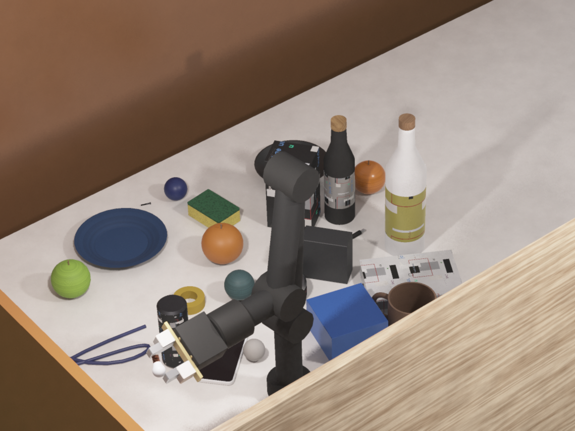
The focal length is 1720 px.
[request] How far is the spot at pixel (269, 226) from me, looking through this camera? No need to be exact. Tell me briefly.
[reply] The spot at pixel (269, 226) sits 3.3 m from the camera.
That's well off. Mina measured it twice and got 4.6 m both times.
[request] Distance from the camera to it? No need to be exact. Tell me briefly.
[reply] The camera is separated from the spot at pixel (269, 226) by 4.6 m.
